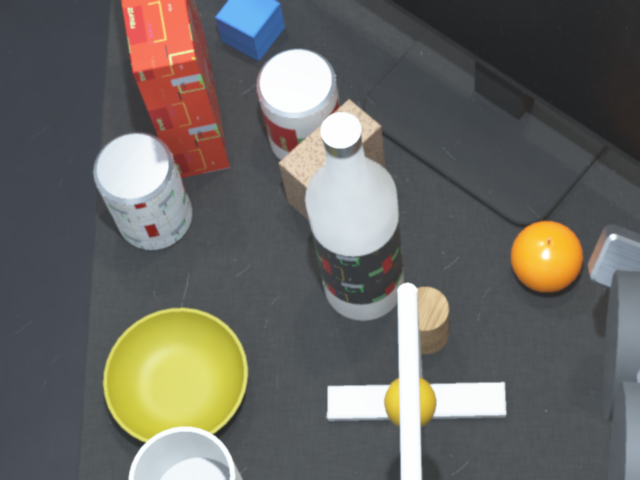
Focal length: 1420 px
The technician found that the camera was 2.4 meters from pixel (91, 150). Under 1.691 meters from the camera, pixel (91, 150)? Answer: no
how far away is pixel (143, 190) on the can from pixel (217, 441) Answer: 0.244 meters
